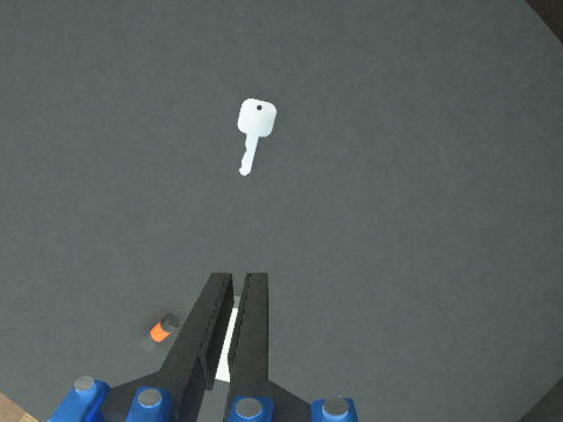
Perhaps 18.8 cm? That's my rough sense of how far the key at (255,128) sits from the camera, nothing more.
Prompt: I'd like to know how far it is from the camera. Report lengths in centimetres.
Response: 21.2 cm.

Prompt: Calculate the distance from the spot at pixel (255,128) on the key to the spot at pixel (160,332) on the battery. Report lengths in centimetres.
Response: 19.7 cm

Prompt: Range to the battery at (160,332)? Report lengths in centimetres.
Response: Its depth is about 25.4 cm.

